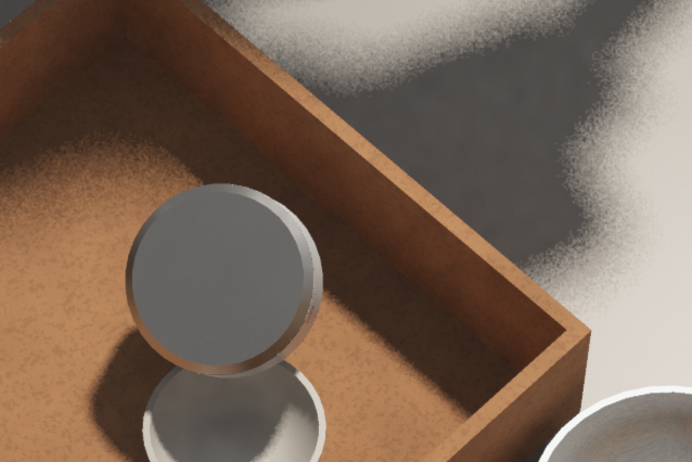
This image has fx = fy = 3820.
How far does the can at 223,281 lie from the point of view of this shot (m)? It's 1.69 meters away.
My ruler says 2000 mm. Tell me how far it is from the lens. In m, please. 2 meters.
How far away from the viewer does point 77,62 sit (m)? 2.16 meters from the camera.
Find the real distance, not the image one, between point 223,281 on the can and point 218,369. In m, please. It comes to 0.05 meters.
